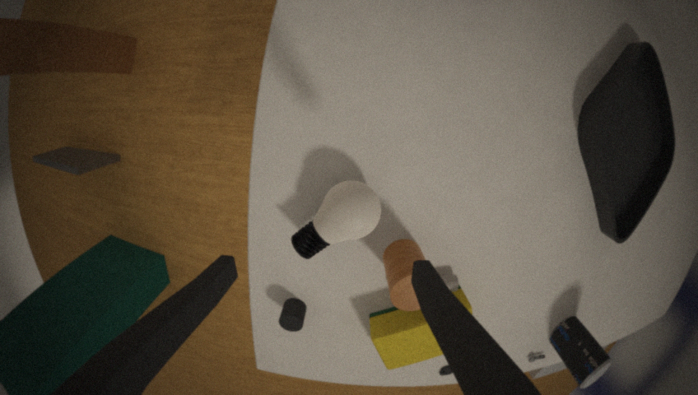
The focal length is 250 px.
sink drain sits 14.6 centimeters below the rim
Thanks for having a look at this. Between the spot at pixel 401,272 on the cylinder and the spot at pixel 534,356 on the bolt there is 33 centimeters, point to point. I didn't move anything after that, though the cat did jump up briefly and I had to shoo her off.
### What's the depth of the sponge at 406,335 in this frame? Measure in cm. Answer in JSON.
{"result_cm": 19.7}

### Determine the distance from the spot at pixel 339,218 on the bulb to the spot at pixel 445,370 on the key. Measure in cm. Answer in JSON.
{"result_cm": 27.5}

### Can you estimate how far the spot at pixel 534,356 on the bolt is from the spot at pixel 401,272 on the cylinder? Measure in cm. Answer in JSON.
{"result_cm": 33}

